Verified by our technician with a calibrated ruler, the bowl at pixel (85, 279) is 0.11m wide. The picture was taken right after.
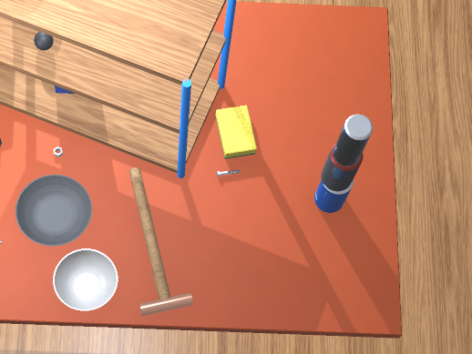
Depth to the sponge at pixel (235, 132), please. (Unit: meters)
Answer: 1.83
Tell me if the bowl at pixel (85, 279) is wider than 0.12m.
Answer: No.
